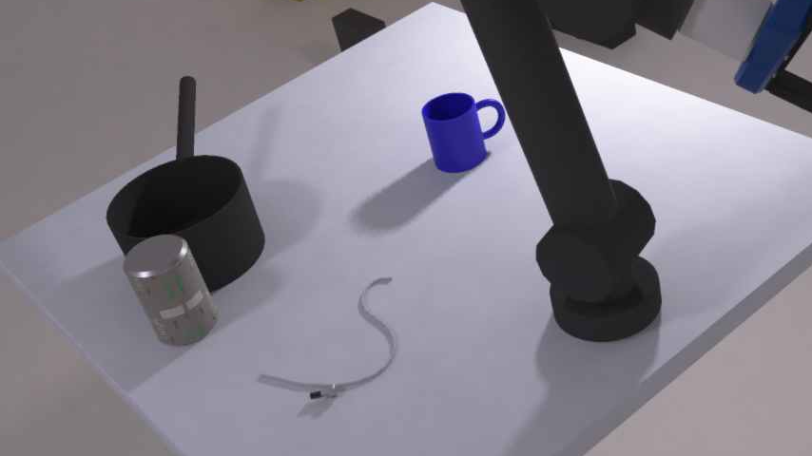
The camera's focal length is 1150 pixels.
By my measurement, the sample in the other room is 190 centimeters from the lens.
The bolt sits 118.5 centimeters from the camera.
